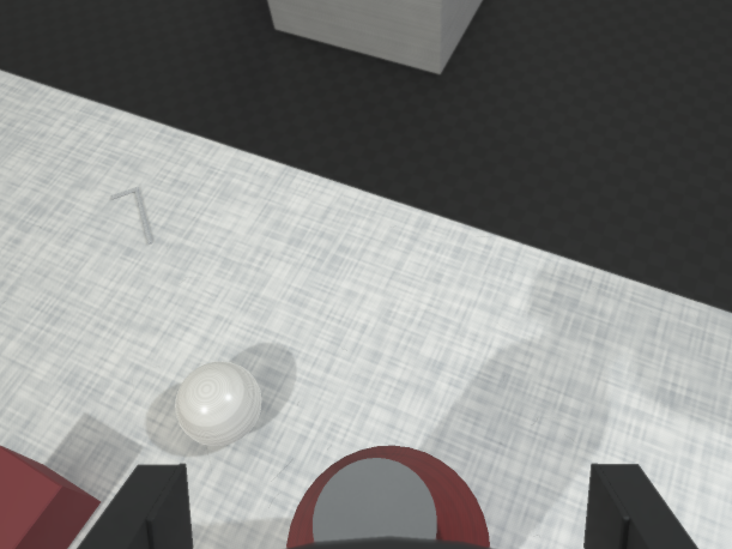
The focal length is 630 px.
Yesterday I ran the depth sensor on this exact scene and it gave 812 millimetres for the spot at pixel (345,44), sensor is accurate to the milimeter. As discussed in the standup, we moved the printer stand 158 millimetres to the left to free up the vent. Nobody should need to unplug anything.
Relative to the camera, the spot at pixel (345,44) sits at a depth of 812 millimetres.
